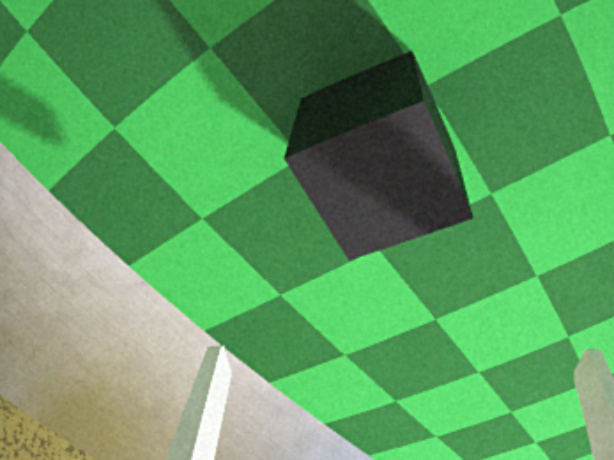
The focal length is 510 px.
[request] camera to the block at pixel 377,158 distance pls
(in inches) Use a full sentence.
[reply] Measured from the camera, the block at pixel 377,158 is 3.8 inches away.
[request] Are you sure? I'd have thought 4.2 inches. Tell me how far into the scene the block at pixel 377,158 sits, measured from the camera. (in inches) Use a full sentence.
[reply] Seen from the camera, the block at pixel 377,158 lies at a depth of 3.8 inches.
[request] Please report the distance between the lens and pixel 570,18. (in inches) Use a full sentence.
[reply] In camera coordinates, pixel 570,18 has a depth of 3.9 inches.
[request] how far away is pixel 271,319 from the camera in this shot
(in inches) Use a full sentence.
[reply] The depth at pixel 271,319 is 6.8 inches.
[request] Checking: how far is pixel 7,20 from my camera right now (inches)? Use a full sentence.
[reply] The camera is separated from pixel 7,20 by 4.4 inches.
